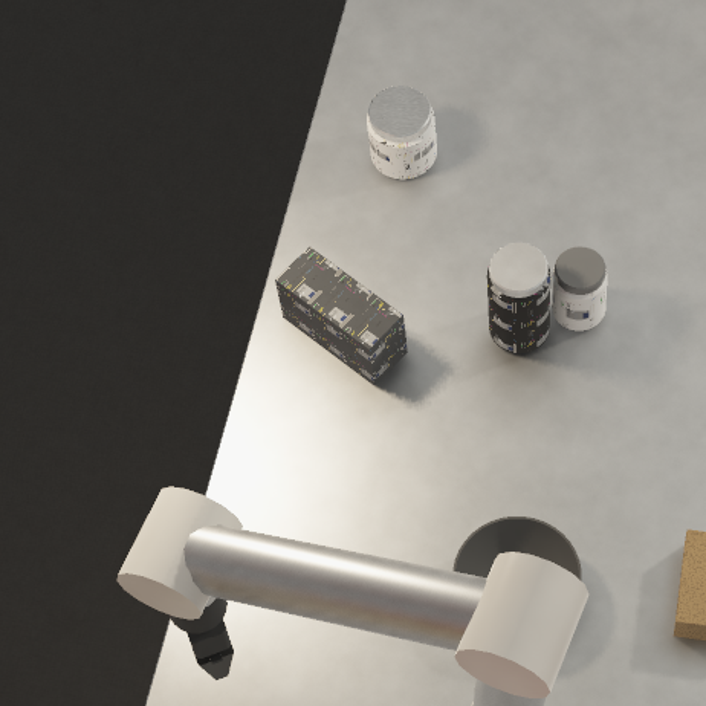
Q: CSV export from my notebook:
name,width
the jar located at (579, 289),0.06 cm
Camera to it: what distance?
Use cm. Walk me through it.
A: 0.06 cm can't be right, so I'll go by the picture.
Real size ≈ 6.5 cm
Edge pixels: (552, 288), (605, 288)
Apparent size = 605 - 552 = 53 px
Focal length ≈ 2090 px
Depth = focal length · real size / apparent size = 2090 · 6.5 / 53 = 256.3 cm
